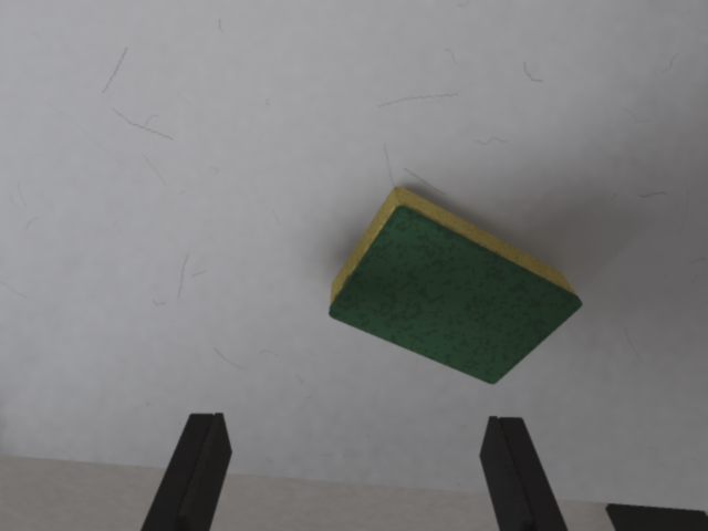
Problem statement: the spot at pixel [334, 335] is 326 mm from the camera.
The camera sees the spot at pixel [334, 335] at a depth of 326 mm.
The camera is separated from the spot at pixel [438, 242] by 236 mm.
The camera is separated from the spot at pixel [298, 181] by 255 mm.
